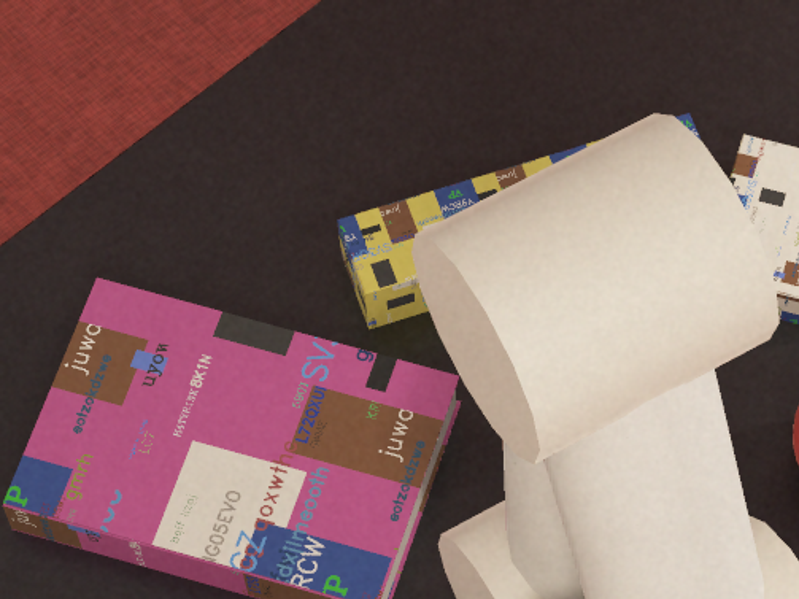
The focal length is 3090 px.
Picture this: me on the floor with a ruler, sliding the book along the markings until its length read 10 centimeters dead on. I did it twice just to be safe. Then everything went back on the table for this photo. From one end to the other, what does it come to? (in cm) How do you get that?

Physical size: about 10.0 cm (given)
There's nothing to calculate: the length is 10.0 cm.
